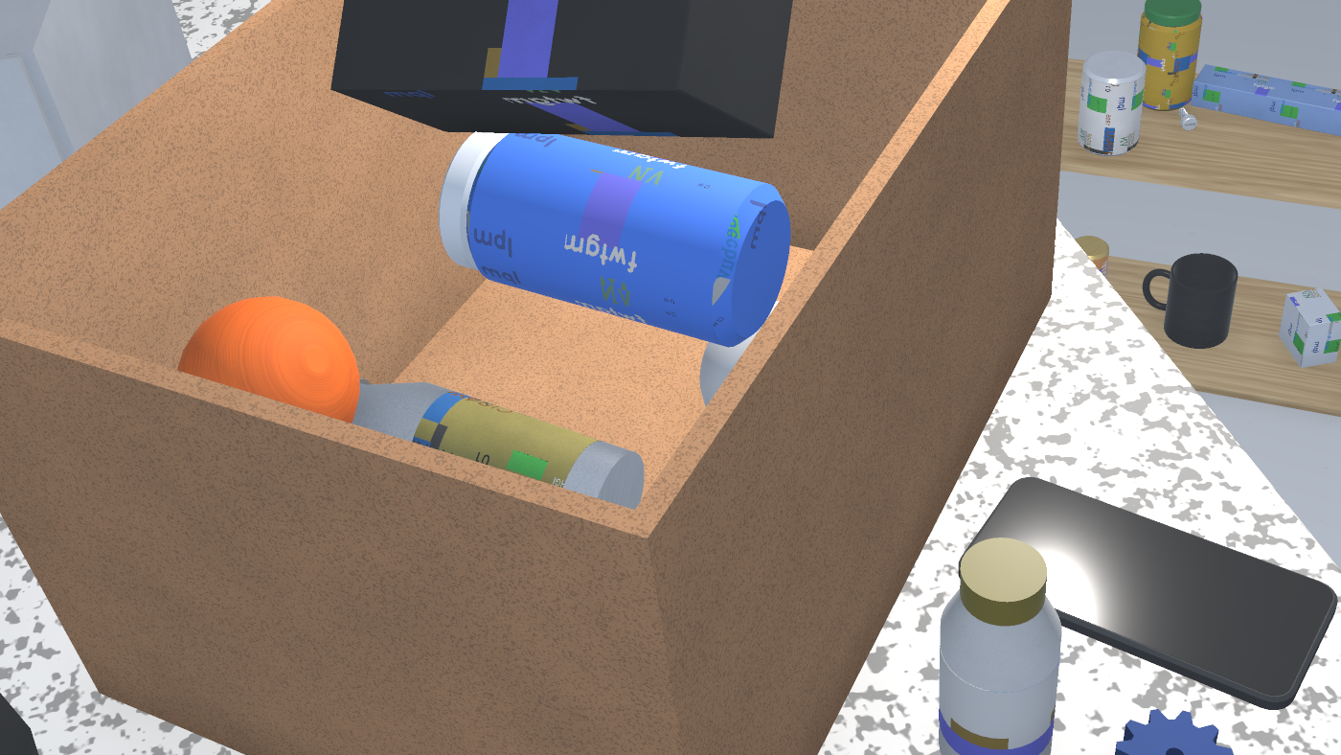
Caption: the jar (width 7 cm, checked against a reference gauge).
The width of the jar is 7 cm.
